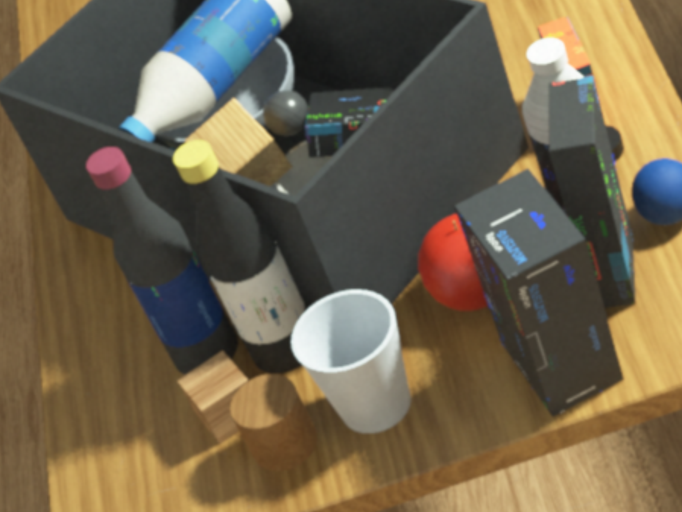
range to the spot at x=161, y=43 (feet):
5.8
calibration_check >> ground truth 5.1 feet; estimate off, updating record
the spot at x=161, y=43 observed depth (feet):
5.1
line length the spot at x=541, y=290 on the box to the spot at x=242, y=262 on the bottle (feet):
0.7
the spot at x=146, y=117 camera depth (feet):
4.6
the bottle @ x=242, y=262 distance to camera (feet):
4.1
